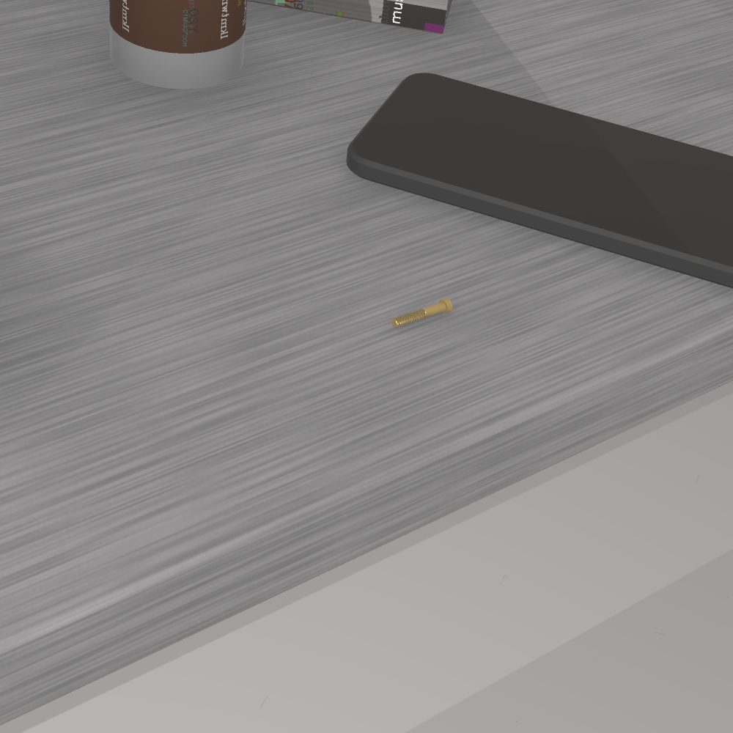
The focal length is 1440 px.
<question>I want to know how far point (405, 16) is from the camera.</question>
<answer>0.61 m</answer>
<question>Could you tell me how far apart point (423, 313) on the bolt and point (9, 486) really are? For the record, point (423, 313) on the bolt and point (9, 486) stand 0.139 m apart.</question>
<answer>0.139 m</answer>
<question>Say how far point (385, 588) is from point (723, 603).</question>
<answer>0.371 m</answer>
